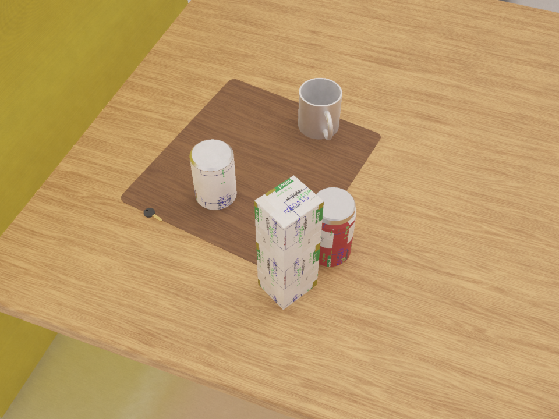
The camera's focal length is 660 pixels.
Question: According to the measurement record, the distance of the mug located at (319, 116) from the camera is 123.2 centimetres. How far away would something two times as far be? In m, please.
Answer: It works out to 2.464 m.

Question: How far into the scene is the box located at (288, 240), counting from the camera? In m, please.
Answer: That's 0.904 m.

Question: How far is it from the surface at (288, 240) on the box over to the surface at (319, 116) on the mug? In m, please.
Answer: 0.399 m

